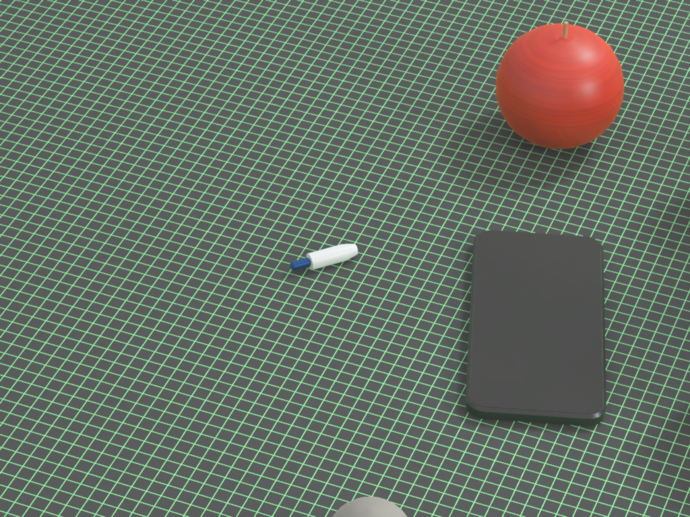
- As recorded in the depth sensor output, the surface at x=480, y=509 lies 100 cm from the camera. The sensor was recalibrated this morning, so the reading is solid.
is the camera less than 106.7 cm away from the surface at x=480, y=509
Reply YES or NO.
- YES
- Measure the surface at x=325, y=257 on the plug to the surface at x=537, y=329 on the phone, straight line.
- 10.8 cm
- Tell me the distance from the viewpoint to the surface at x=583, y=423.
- 103.9 cm
